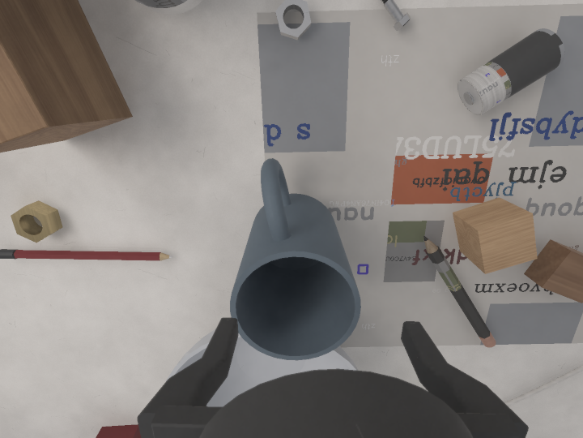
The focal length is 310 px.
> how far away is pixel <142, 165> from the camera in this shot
~23.1 cm.
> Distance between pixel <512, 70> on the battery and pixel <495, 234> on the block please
~10.1 cm.
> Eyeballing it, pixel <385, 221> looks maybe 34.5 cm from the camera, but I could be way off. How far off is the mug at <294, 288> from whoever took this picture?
~23.2 cm.
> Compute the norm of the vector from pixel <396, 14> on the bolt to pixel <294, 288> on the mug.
~19 cm.
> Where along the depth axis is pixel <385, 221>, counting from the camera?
~24.6 cm.
